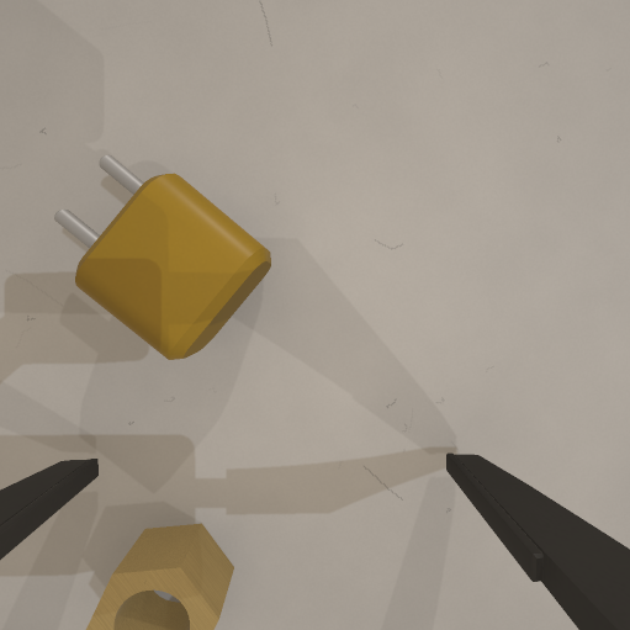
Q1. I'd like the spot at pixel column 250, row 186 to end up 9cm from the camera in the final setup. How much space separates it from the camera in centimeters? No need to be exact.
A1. 10cm

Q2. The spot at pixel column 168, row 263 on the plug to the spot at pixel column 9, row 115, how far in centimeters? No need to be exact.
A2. 8cm

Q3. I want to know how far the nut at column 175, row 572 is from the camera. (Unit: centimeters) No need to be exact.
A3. 9cm

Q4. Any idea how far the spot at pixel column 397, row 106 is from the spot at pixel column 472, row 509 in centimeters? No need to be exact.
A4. 13cm

